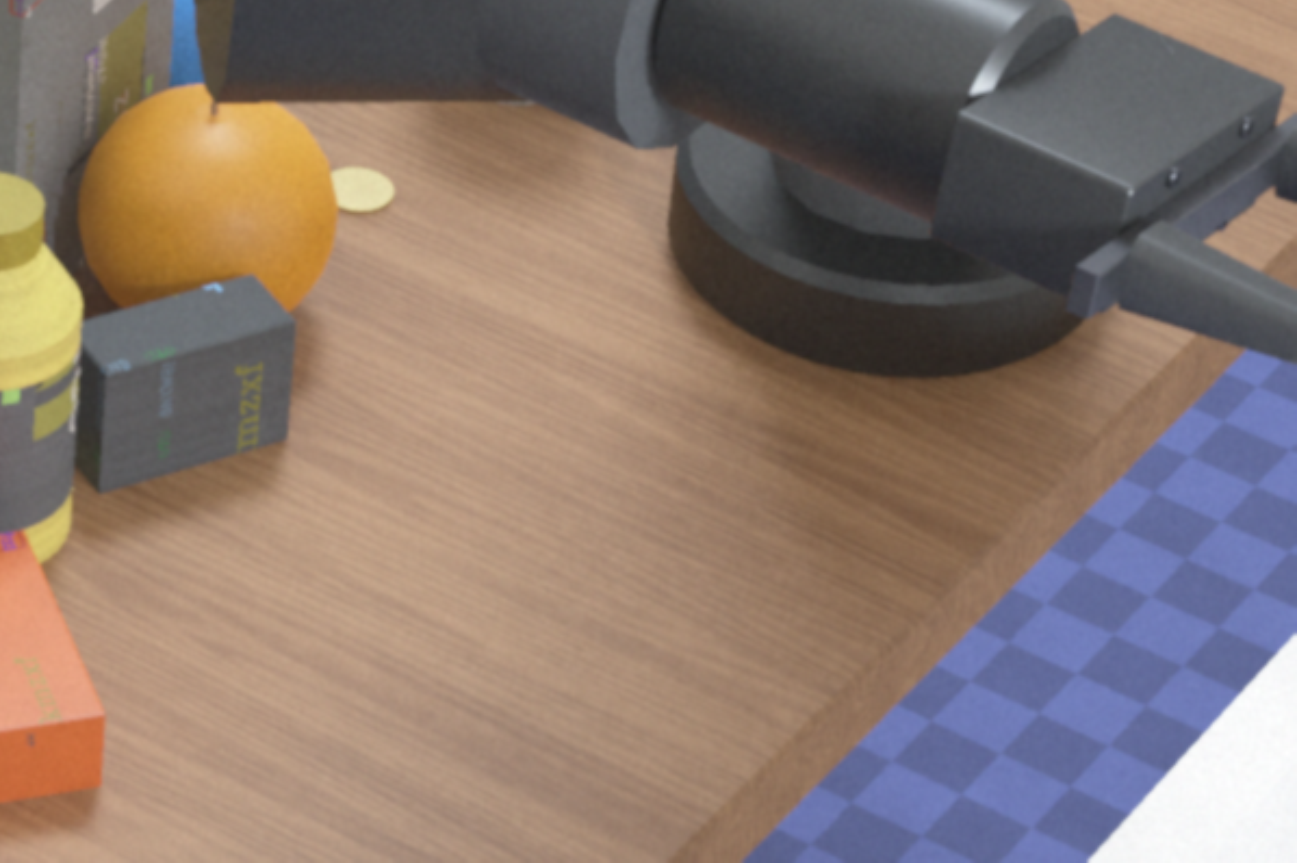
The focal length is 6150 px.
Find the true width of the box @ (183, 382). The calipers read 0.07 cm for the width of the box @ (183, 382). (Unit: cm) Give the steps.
0.07 cm can't be right, so I'll go by the picture.
Distance ≈ 179.6 cm
Edges: (76, 411), (293, 351)
Apparent size = √((293 - 76)² + (411 - 351)²) = 225 px
Actual size = distance × apparent size / focal length = 179.6 × 225 / 6150 = 6.6 cm
